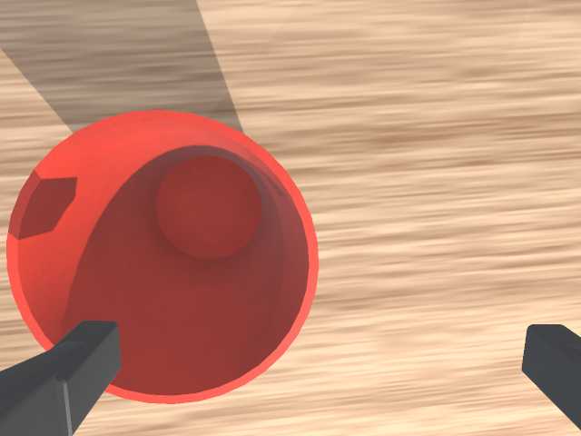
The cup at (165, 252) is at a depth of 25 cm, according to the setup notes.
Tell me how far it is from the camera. The camera depth at the cup at (165, 252) is 25 cm.
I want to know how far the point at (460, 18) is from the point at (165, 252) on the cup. A straight line from the point at (165, 252) on the cup to the point at (460, 18) would be 23.5 cm long.
